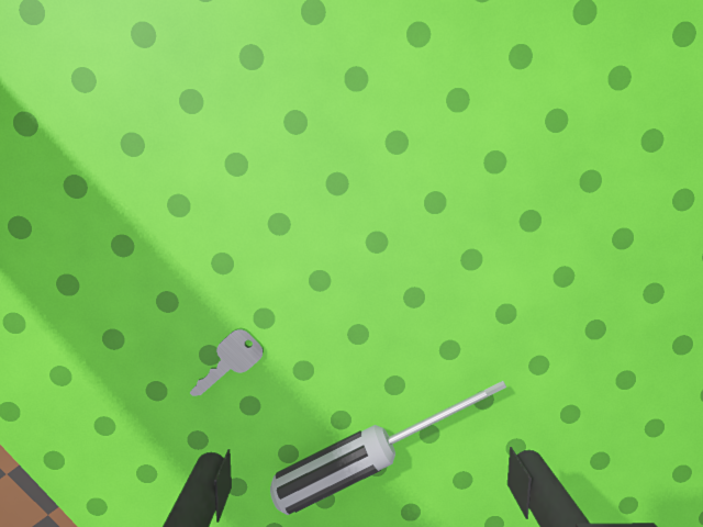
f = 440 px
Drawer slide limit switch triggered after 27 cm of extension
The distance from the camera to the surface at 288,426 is 22 cm.
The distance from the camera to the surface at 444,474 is 23 cm.
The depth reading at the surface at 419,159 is 20 cm.
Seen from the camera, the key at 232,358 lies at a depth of 21 cm.
